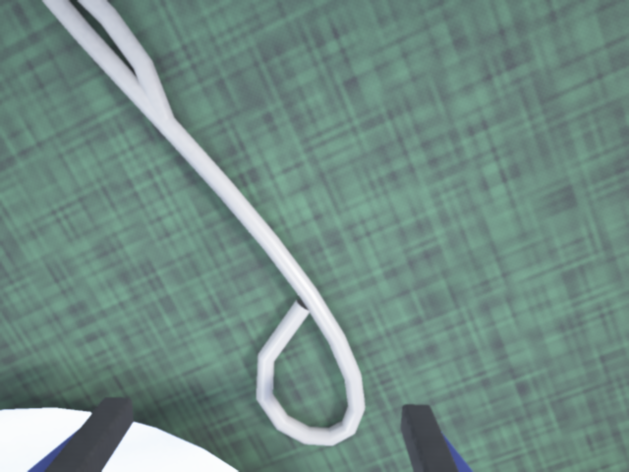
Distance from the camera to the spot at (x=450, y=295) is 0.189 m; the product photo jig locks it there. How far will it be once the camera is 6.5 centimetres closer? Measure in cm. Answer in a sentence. It works out to 12.4 centimetres.
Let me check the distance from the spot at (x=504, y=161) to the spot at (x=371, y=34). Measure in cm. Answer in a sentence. It comes to 7.4 centimetres.
